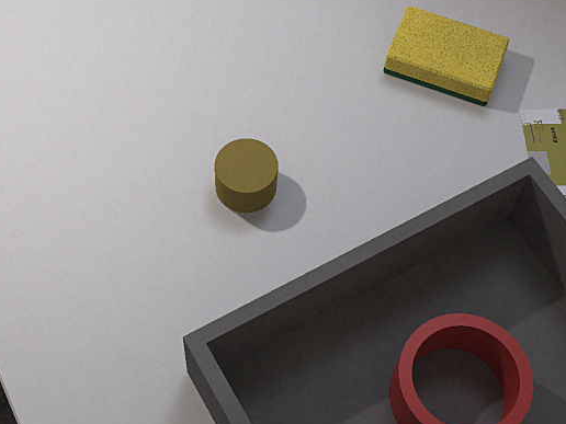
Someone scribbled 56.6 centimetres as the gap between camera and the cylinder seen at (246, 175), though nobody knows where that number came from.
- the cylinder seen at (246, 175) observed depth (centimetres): 79.1
